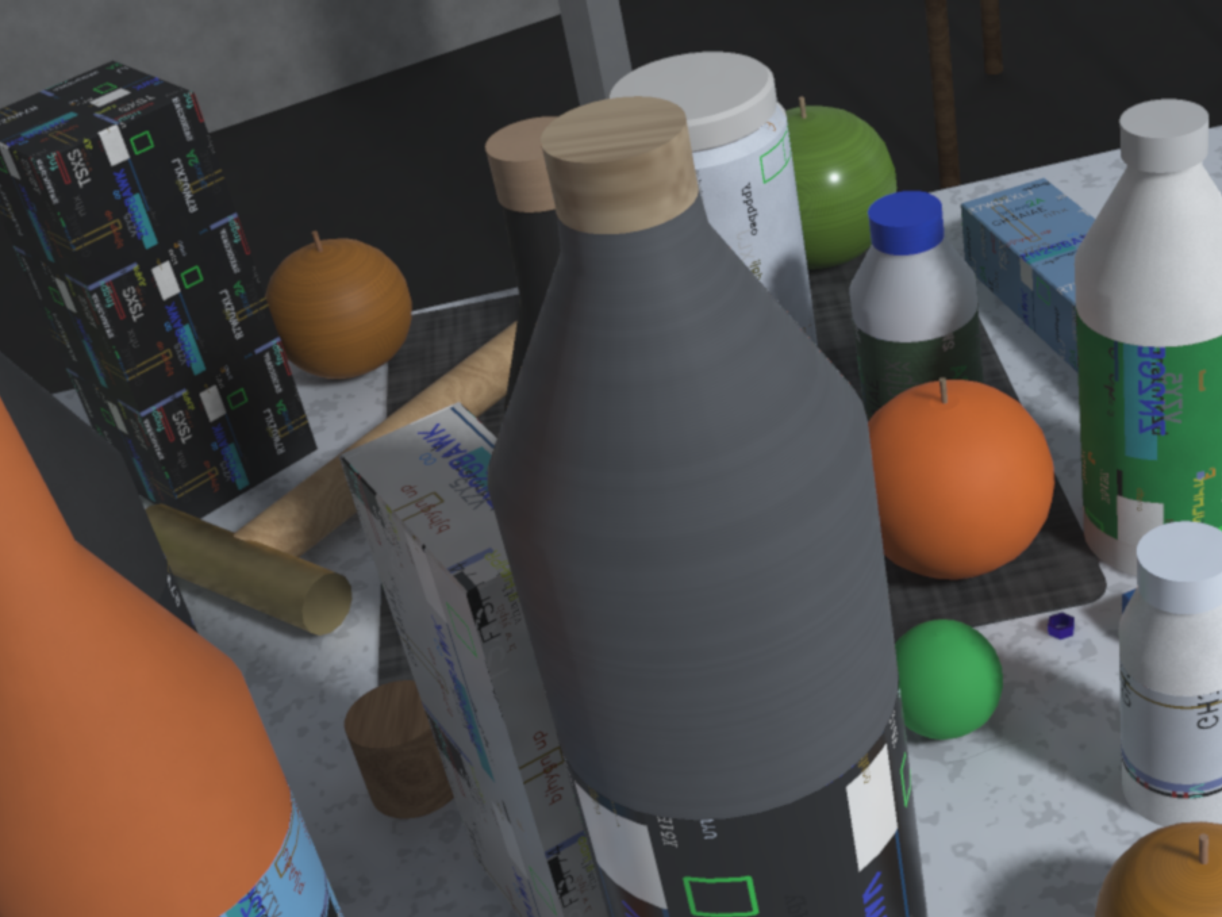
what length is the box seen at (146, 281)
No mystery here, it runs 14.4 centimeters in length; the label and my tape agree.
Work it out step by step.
Physical size ≈ 14.4 cm (from the question)
So the length is 14.4 cm.
